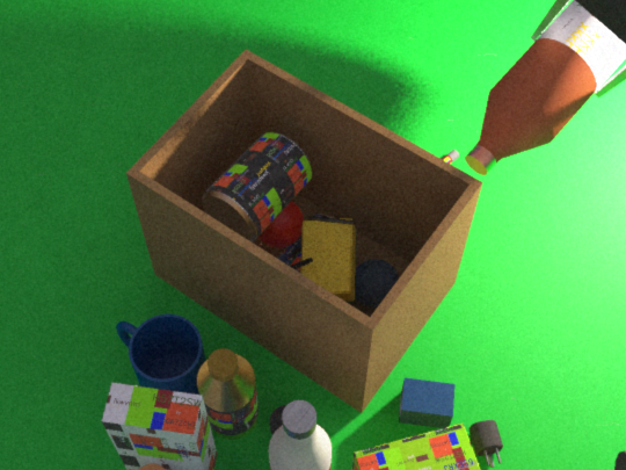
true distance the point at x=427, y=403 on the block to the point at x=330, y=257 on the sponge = 18.9 centimetres
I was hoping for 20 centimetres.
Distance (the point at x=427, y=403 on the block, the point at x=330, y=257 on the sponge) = 18.9 centimetres
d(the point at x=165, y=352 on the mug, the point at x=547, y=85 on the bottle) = 51.5 centimetres
